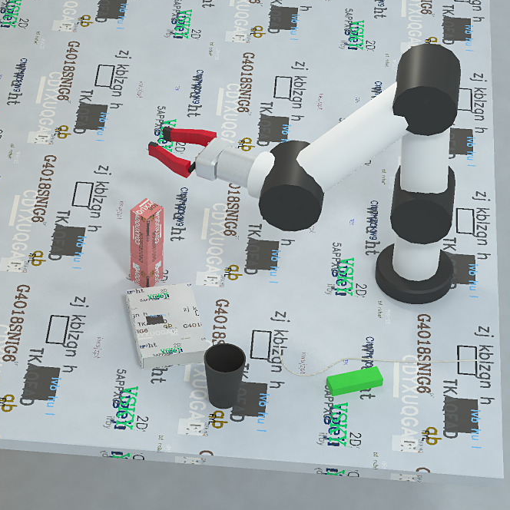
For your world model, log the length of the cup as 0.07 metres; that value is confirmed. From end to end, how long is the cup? 0.07 metres
